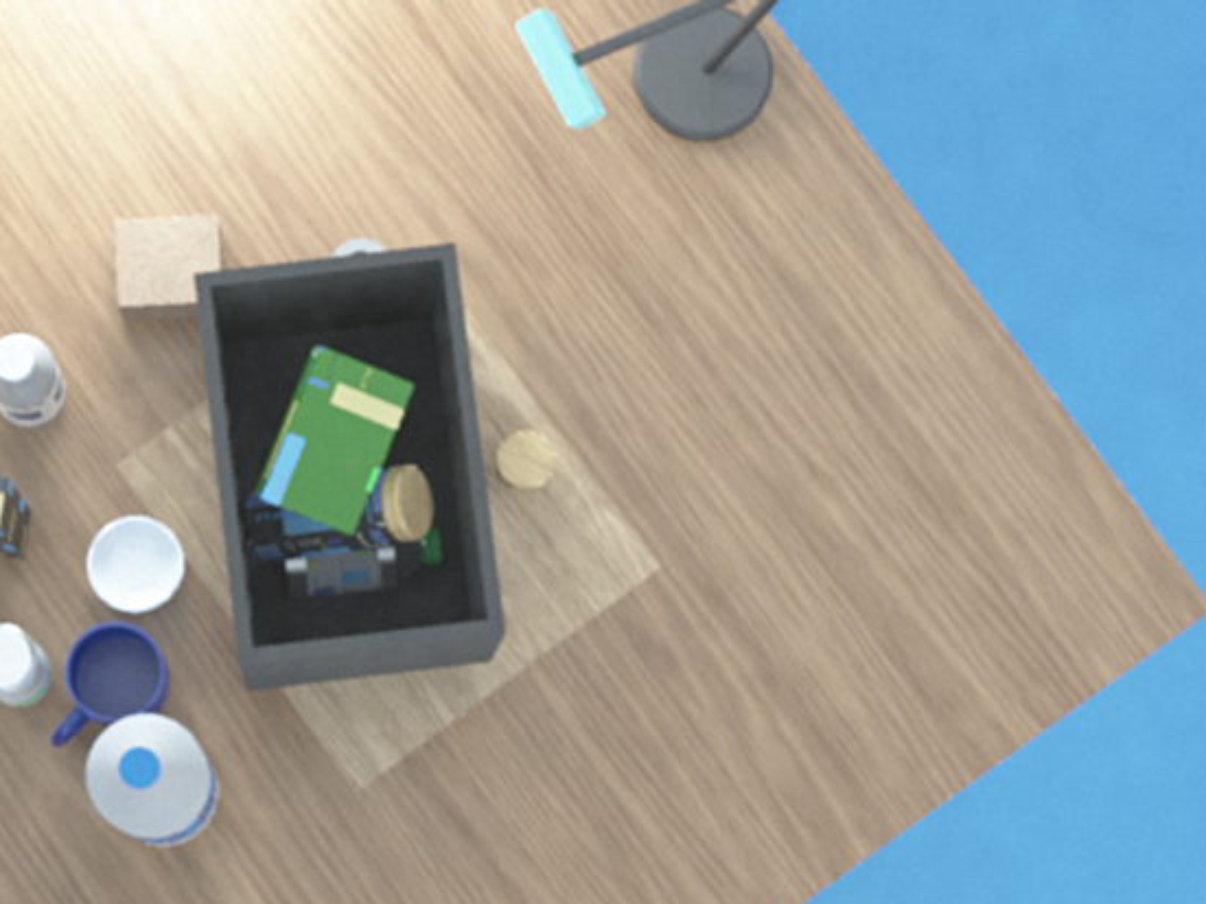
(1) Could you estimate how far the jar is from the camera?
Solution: 2.31 meters
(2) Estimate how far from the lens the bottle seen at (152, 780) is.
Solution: 2.14 meters
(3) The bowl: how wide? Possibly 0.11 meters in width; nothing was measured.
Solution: 0.08 meters
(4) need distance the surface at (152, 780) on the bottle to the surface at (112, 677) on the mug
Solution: 0.33 meters
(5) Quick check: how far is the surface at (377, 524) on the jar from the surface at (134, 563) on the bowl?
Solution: 0.25 meters
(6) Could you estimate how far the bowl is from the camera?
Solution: 2.47 meters
